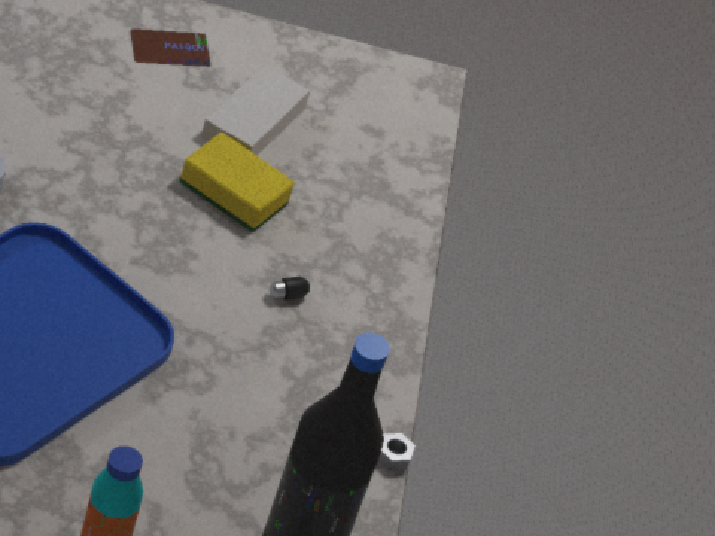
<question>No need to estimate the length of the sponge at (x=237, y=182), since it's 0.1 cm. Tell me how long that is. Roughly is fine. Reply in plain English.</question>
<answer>Roughly 0.1 metres. The 0.1 cm figure must have the wrong number or unit.</answer>
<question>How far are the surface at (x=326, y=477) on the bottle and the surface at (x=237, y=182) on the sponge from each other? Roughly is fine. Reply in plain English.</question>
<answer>Around 0.5 metres.</answer>
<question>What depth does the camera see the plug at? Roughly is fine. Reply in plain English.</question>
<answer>Estimated at 2.5 metres.</answer>
